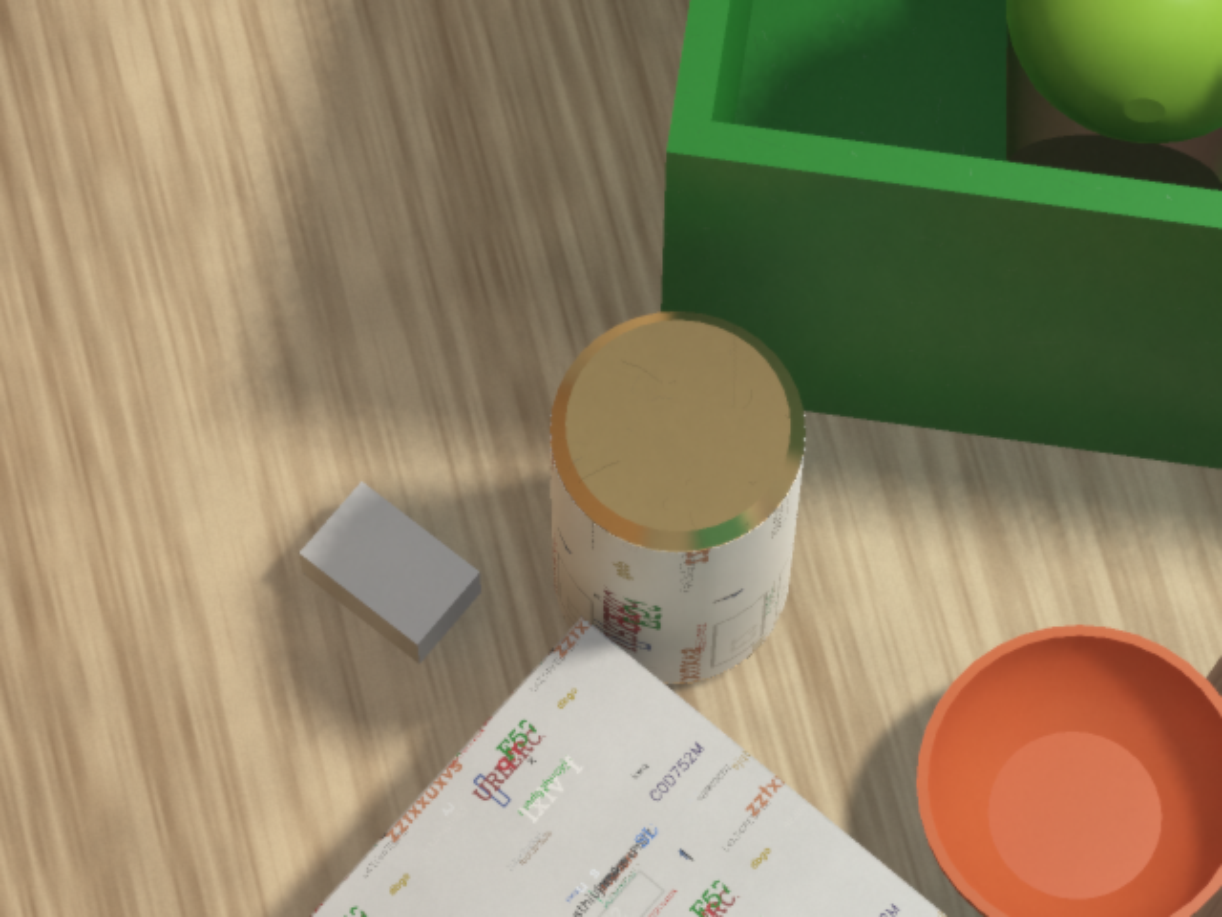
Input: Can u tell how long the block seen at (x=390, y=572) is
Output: 0.05 m
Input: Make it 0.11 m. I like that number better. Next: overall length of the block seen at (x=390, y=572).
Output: 0.05 m
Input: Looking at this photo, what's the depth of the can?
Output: 1.27 m
